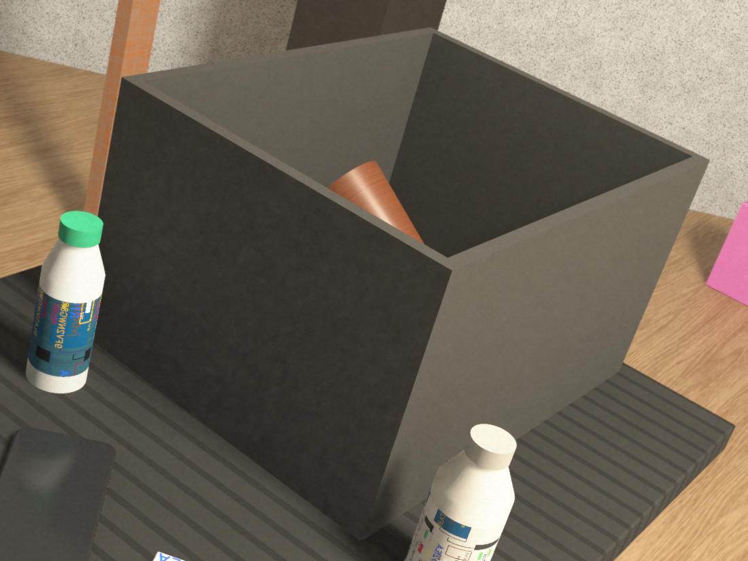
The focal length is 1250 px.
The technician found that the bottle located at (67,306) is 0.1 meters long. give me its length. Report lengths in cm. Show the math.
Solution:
True size ~ 10.0 cm (from the question)
There's nothing to calculate: the length is 10.0 cm.
